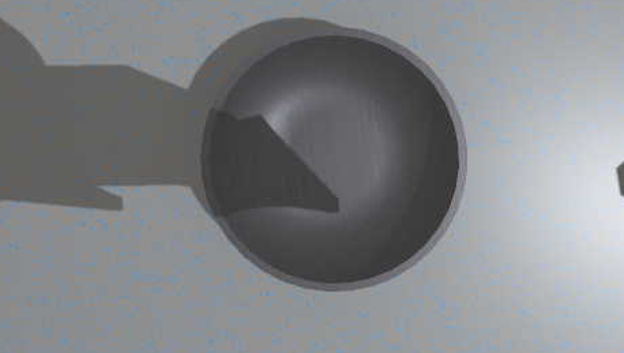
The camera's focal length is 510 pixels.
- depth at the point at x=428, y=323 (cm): 21.3
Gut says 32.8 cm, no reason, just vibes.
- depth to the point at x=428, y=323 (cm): 21.3
